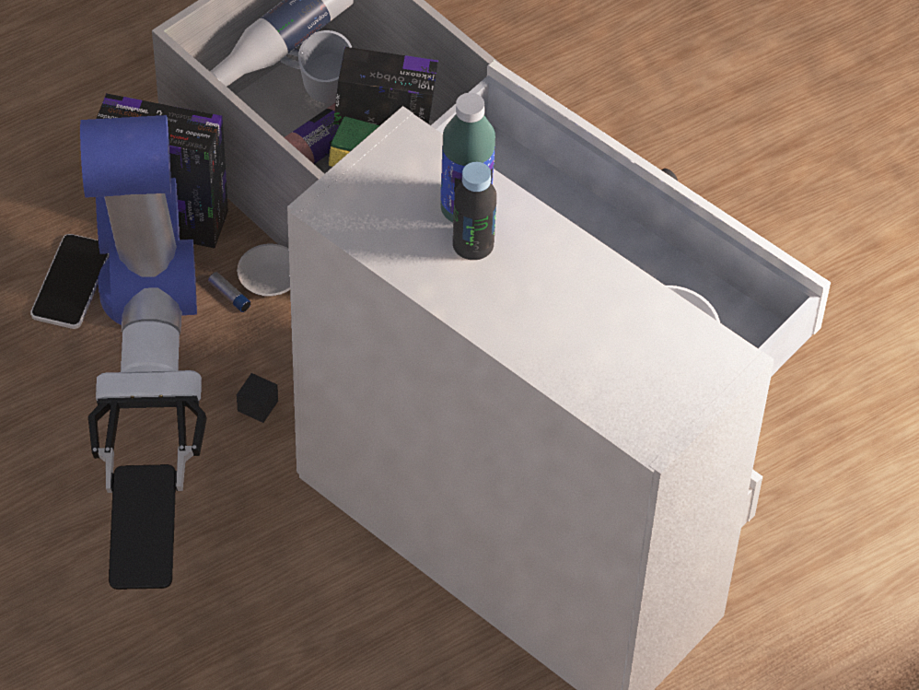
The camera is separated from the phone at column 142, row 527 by 3.37 m.
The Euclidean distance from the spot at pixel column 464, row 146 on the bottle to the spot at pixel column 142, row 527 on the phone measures 0.62 m.
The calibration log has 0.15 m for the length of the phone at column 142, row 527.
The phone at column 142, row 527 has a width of 0.07 m.
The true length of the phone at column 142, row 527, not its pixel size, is 0.15 m.
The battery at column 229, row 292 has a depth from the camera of 3.84 m.
